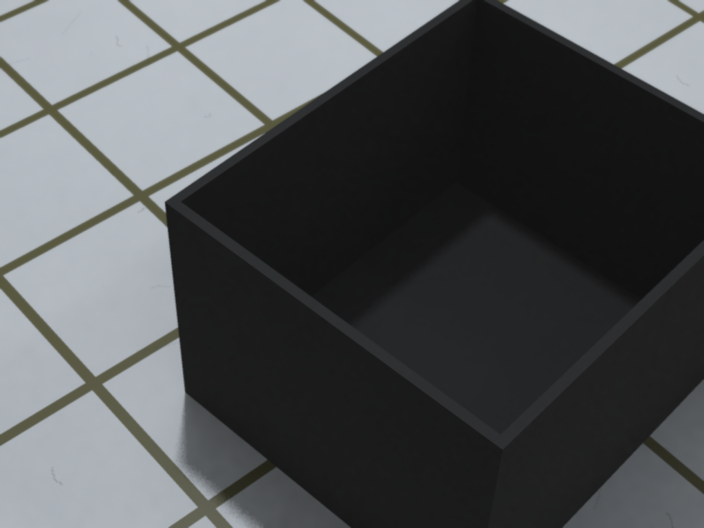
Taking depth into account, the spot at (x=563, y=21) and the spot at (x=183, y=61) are 143 mm apart.
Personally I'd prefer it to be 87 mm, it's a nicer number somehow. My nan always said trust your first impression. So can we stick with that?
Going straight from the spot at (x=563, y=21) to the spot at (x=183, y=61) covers 143 mm.
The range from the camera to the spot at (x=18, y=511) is 370 mm.
